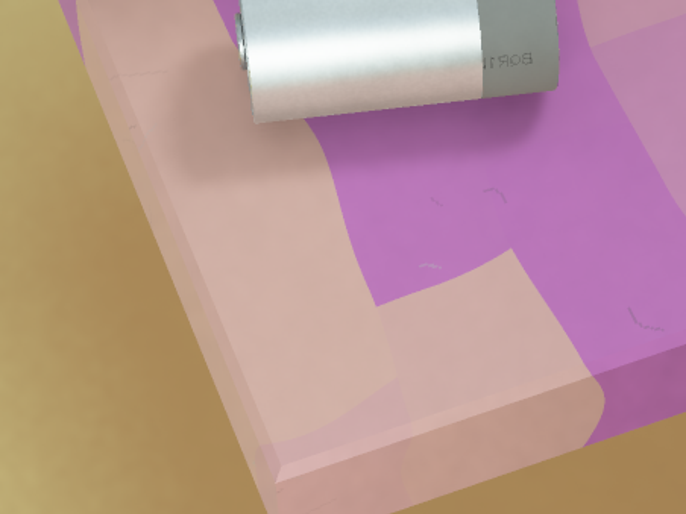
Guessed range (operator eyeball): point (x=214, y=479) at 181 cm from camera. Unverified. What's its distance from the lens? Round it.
About 143 cm.
